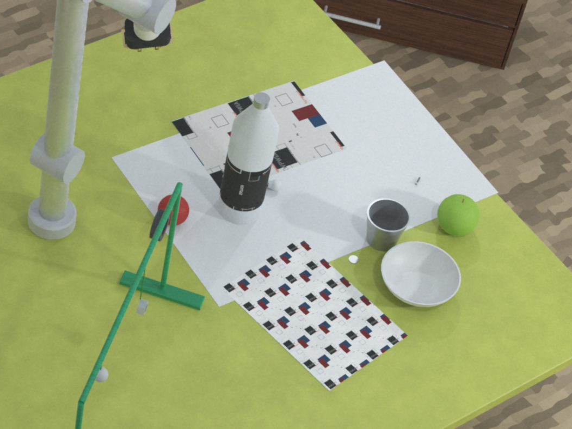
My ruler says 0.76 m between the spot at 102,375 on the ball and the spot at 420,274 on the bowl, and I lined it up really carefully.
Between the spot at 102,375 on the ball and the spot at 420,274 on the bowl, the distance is 0.76 m.
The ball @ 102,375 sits 2.75 m from the camera.
